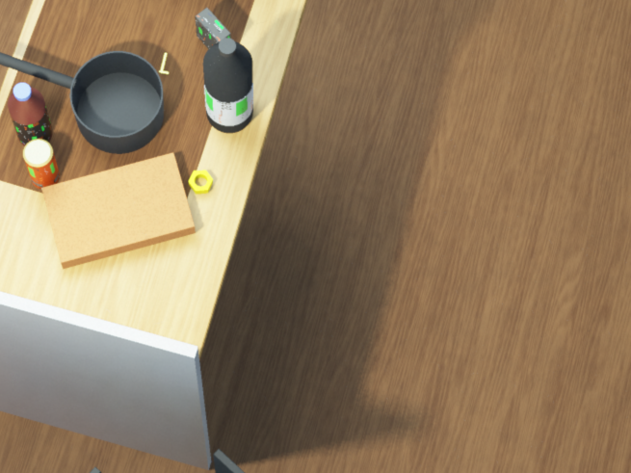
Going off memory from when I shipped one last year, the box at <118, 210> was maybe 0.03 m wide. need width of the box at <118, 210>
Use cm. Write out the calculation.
Distance: about 342.5 cm
Endpoints: (107, 170), (129, 250)
Size in pixels = sqrt((129 - 107)^2 + (250 - 170)^2) = 83 px
Focal length: about 1890 px
Actual size = distance * size in pixels / focal length = 342.5 * 83 / 1890 = 15.0 cm
